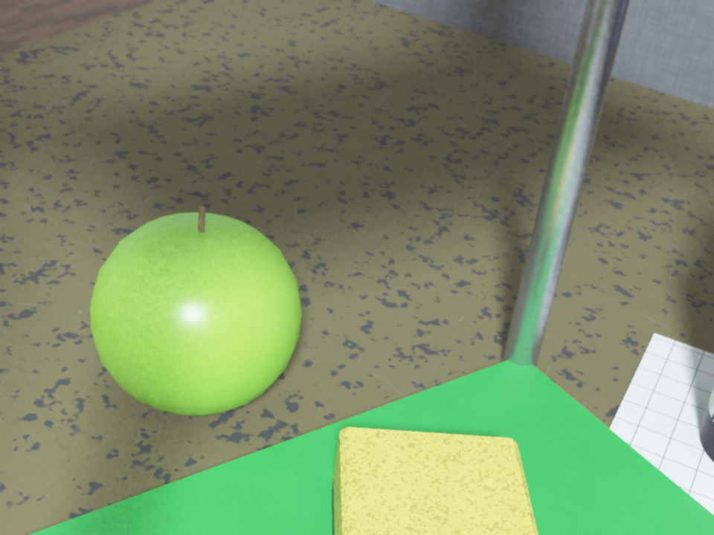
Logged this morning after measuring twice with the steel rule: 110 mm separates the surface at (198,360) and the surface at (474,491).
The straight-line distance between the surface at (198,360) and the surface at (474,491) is 110 mm.
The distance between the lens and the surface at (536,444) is 439 mm.
